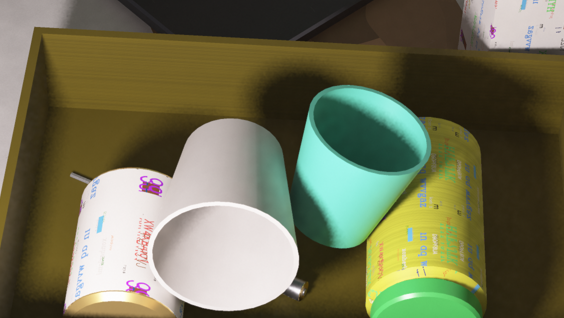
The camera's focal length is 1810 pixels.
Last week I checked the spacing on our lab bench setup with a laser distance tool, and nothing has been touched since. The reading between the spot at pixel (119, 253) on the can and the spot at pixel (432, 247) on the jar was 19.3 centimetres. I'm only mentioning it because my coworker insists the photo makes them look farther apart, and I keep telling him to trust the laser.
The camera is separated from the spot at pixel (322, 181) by 110.4 centimetres.
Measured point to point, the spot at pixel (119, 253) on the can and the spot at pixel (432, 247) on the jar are 19.3 centimetres apart.
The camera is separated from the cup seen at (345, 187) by 109.7 centimetres.
